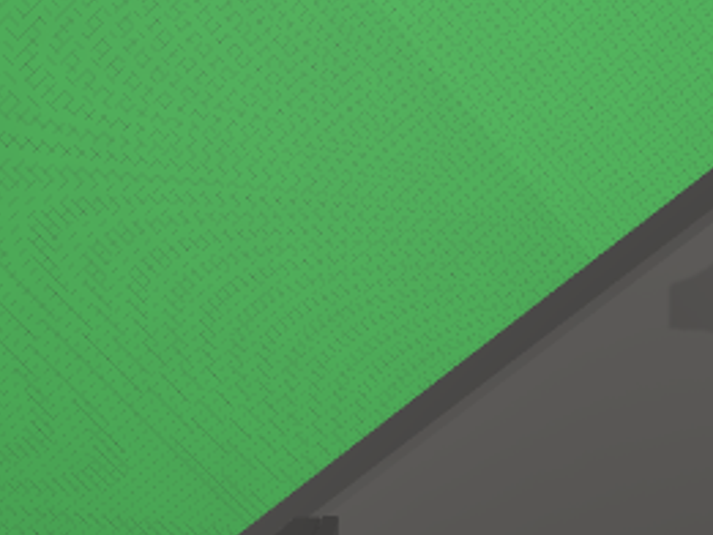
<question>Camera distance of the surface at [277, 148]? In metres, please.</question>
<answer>1.072 m.</answer>
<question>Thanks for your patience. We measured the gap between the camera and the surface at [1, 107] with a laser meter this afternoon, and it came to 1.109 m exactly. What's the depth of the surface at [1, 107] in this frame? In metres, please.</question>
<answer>1.109 m.</answer>
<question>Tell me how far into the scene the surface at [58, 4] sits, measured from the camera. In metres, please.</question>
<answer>1.062 m.</answer>
